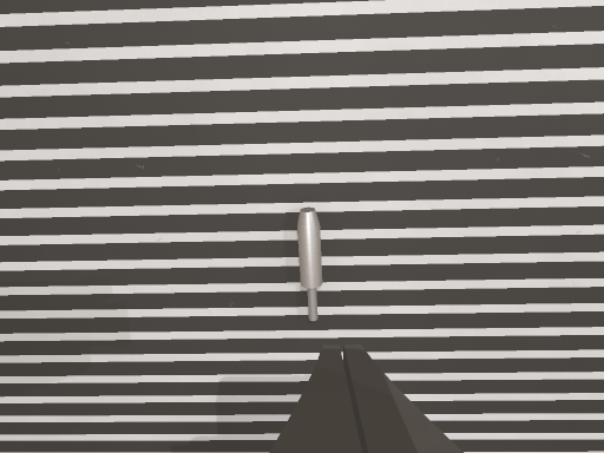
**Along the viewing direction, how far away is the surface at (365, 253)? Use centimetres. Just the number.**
19.4

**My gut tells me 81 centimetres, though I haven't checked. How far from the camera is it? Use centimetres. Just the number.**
19.4

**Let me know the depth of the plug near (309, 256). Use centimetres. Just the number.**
18.5

